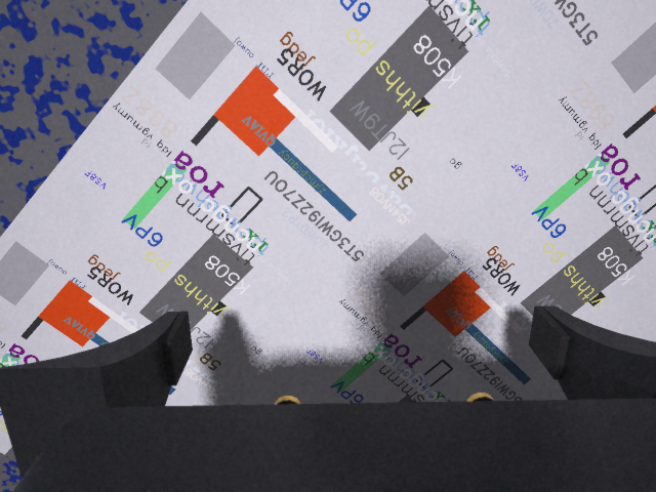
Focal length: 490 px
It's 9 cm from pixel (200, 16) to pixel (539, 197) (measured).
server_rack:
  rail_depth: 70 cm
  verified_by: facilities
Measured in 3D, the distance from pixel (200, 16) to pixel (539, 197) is 9 cm.
